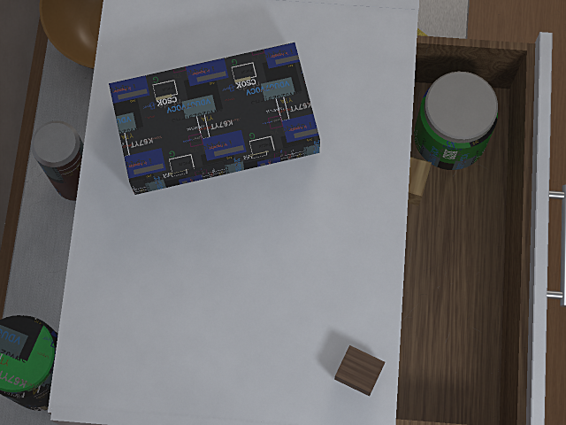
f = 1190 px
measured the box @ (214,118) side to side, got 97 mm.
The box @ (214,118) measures 97 mm across.
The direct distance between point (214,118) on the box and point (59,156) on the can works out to 255 mm.
